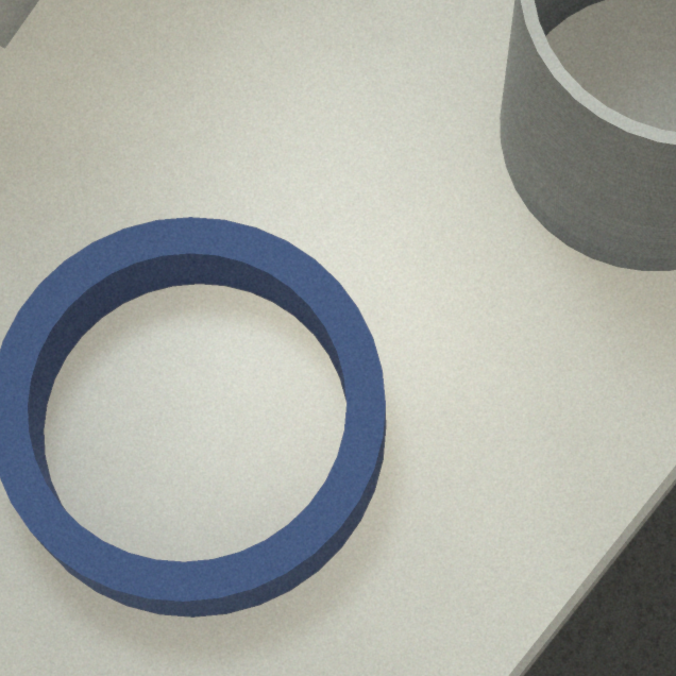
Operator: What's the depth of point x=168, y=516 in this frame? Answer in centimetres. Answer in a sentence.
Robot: Point x=168, y=516 sits about 50.7 cm away.
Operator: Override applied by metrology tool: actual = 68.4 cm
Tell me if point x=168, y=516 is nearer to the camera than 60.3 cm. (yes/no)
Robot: No.
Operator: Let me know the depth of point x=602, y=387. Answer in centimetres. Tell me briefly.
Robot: Depth: 69.3 cm.
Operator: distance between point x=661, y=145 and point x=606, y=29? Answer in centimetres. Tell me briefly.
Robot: 13.7 cm
